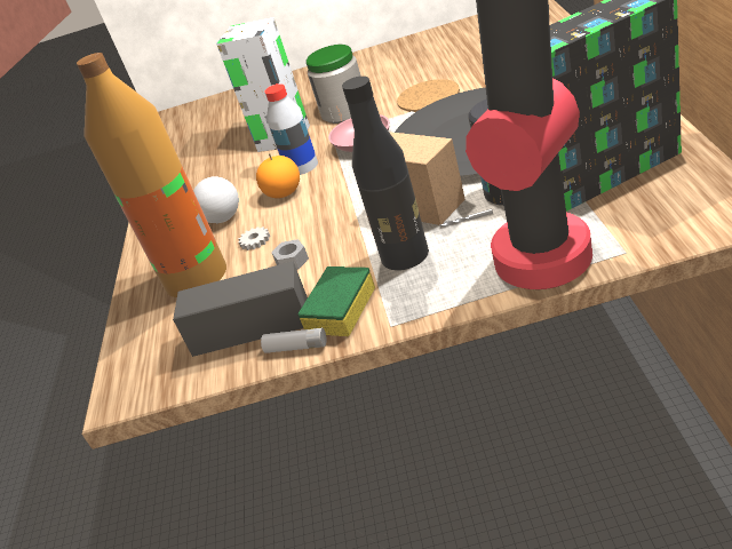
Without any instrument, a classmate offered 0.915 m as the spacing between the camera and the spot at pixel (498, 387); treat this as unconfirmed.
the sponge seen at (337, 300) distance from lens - 0.891 m.
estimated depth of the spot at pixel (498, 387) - 1.823 m.
